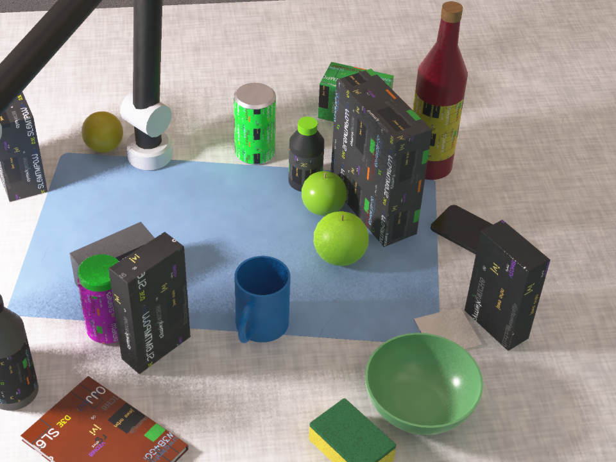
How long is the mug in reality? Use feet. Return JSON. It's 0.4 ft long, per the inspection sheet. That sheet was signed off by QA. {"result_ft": 0.4}
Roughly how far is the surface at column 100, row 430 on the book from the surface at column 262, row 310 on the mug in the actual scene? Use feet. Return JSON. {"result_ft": 0.9}
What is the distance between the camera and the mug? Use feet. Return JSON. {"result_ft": 4.8}
